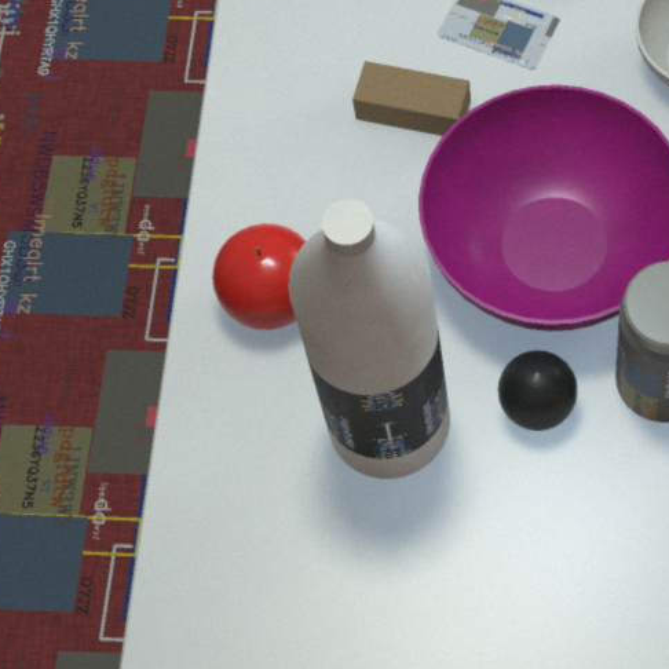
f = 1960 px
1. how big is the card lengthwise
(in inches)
About 3.3 inches
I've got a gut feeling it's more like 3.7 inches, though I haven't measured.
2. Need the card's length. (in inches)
About 3.3 inches
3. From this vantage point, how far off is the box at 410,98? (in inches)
About 59.4 inches
